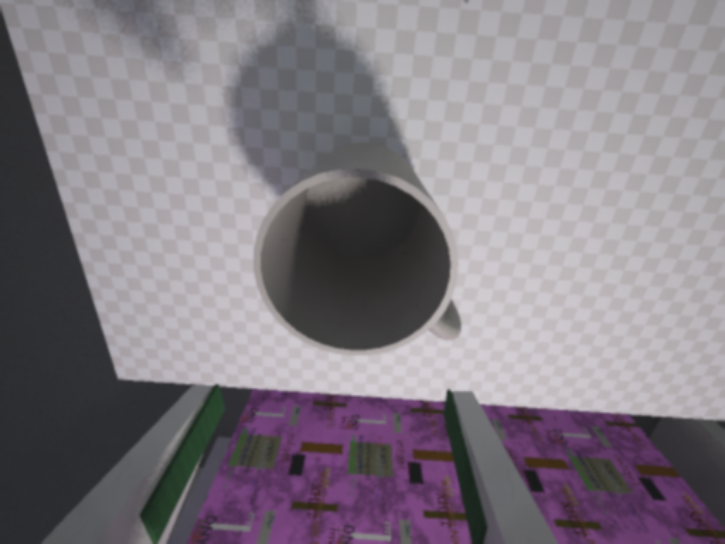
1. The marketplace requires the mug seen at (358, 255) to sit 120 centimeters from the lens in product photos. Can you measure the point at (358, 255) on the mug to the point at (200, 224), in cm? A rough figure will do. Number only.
12
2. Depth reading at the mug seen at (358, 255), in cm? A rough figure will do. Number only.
25
